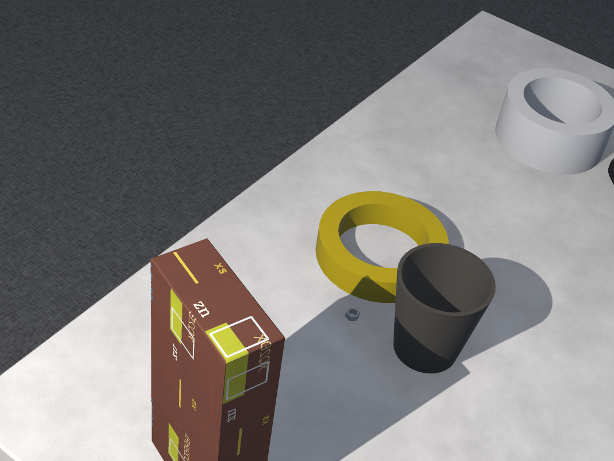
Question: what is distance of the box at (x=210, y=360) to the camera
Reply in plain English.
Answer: I'd say 19.5 in.

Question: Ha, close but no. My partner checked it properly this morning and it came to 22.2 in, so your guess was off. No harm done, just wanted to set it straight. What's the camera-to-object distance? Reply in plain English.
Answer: 22.2 in.

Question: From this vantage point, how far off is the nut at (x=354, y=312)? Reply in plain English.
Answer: The camera is 33.6 in from the nut at (x=354, y=312).

